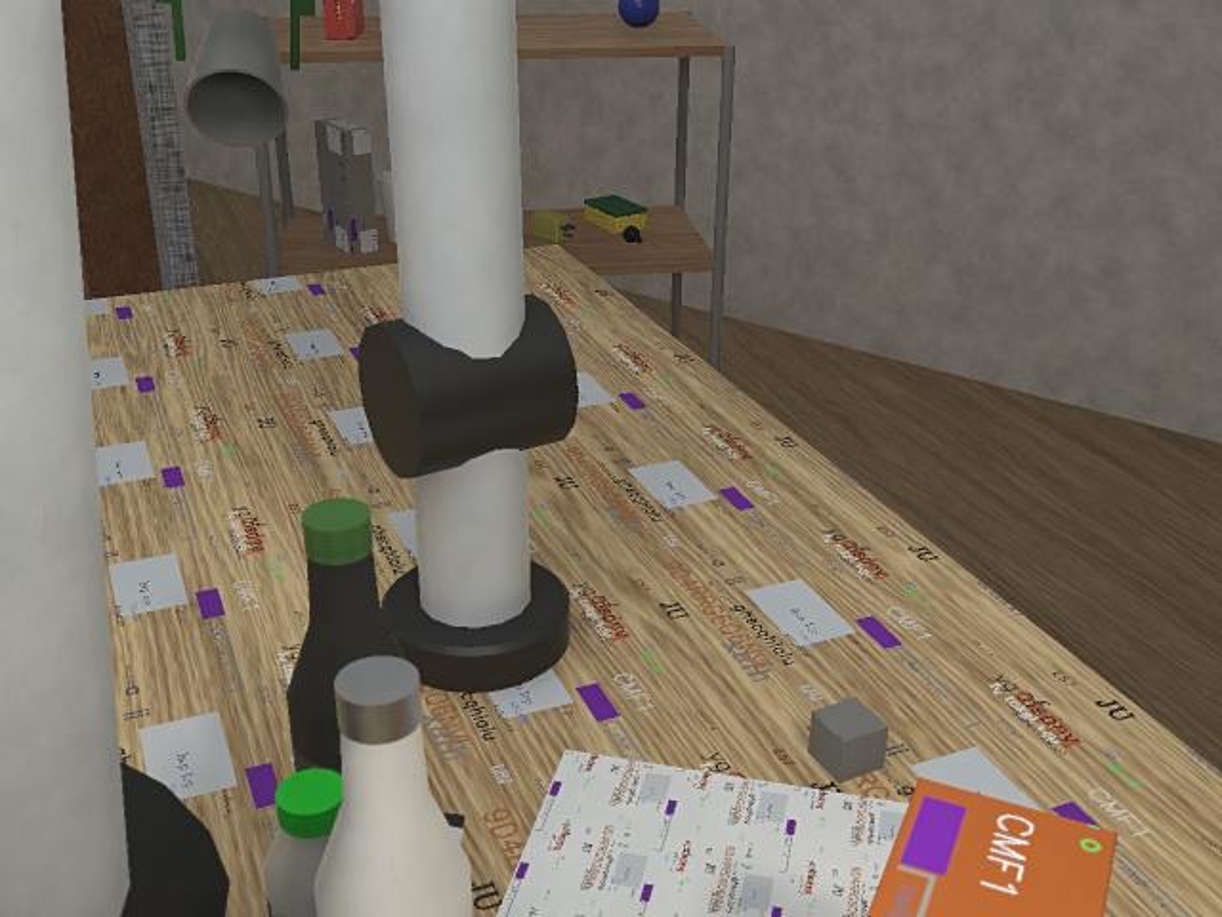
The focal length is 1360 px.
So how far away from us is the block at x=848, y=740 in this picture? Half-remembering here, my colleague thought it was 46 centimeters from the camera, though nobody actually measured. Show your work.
Physical size: about 4.9 cm
Opposite edges: (810, 752), (888, 726)
Size in pixels = sqrt((888 - 810)^2 + (752 - 726)^2) = 82 px
Distance = focal length * physical size / size in pixels = 1360 * 4.9 / 82 = 81.3 cm
